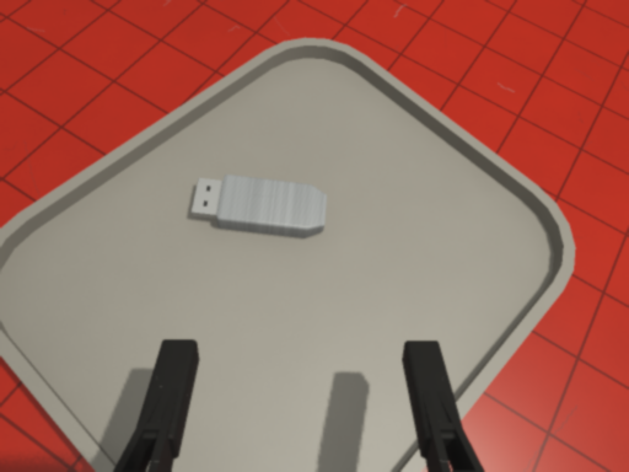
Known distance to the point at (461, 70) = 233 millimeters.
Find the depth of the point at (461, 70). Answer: 233 millimeters.
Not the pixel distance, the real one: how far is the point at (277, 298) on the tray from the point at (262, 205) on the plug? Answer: Approximately 31 millimeters.
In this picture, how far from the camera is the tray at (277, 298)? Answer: Approximately 175 millimeters.
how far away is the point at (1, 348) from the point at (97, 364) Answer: Approximately 25 millimeters.
